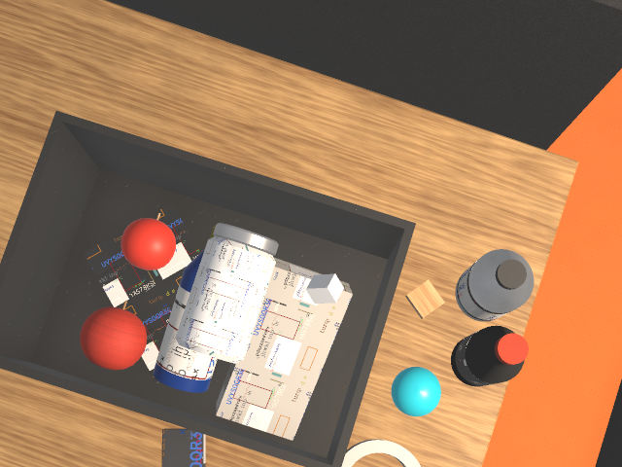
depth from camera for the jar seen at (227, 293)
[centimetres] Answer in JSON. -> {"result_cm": 113.6}
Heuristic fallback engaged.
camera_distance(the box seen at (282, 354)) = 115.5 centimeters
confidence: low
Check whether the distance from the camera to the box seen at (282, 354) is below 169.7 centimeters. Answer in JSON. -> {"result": true}
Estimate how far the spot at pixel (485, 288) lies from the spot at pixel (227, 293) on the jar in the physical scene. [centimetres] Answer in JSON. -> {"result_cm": 27.4}
